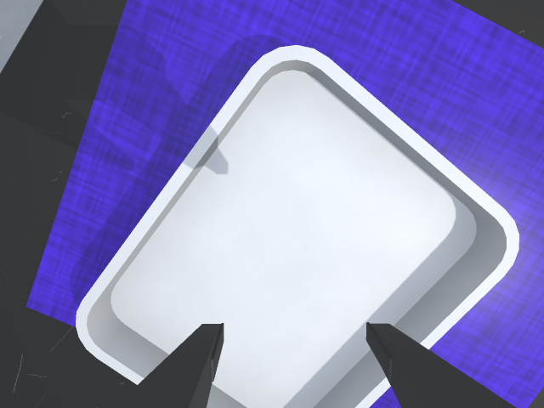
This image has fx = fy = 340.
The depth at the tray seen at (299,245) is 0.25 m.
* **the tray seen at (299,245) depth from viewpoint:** 0.25 m.
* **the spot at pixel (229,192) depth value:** 0.243 m.
